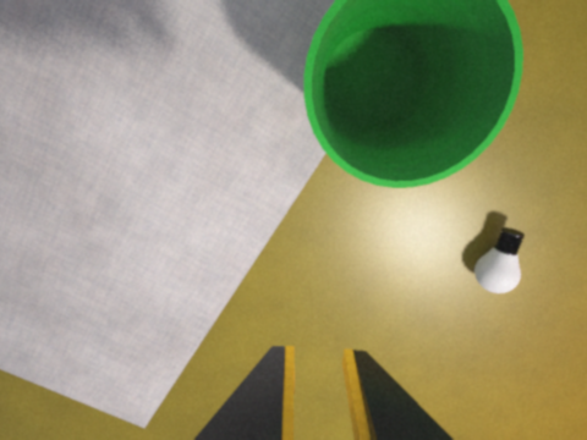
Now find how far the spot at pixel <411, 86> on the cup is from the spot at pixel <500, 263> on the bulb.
roughly 0.126 meters

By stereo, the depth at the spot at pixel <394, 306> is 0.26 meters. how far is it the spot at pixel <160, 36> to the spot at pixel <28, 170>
roughly 0.113 meters

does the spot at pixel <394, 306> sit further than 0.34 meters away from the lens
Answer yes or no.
no

